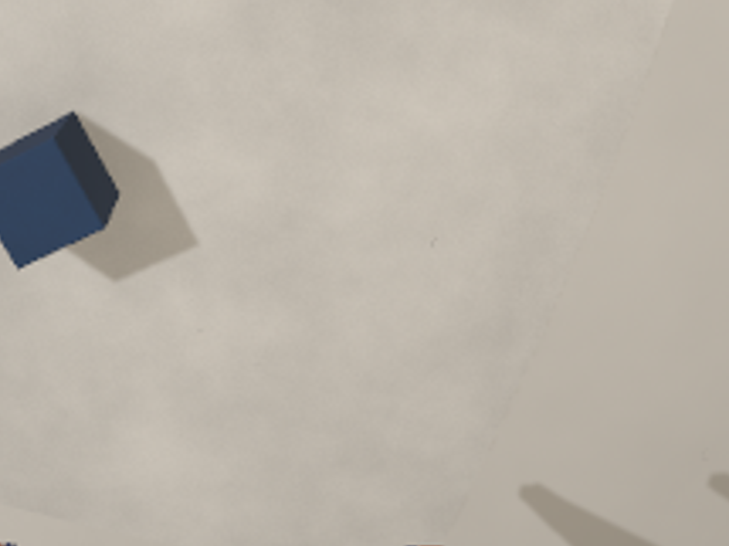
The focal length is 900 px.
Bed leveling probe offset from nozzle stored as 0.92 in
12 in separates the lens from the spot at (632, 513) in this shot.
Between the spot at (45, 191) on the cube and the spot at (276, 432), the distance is 4.3 in.
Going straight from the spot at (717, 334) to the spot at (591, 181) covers 2.8 in.
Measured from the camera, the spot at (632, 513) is 12 in away.
